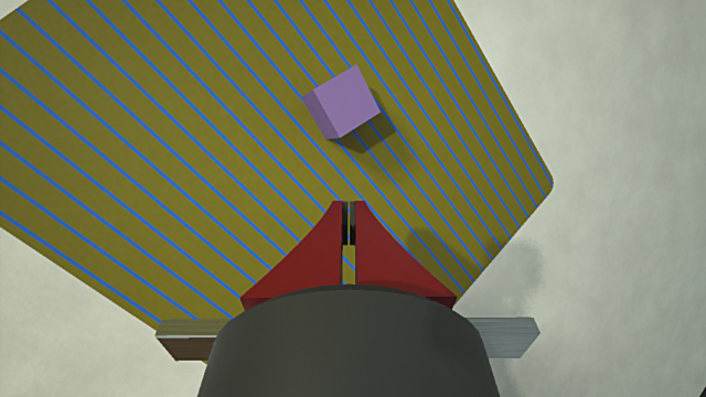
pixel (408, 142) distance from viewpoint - 30.6 centimeters.
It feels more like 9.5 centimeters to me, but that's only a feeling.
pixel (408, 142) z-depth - 30.6 centimeters.
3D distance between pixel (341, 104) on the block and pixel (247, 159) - 8.6 centimeters.
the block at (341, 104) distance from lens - 23.8 centimeters.
